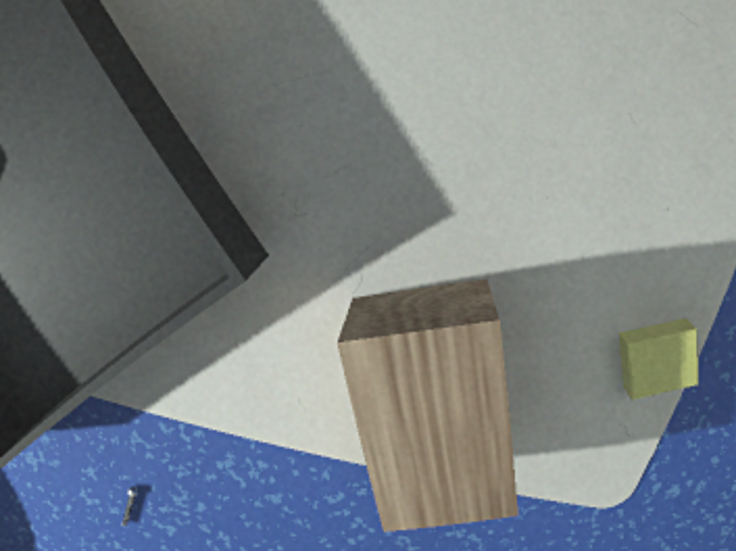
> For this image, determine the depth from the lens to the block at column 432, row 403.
around 6.9 in
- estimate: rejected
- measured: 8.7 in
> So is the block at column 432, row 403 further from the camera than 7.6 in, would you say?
yes
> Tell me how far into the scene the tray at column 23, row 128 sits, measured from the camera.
around 9.8 in
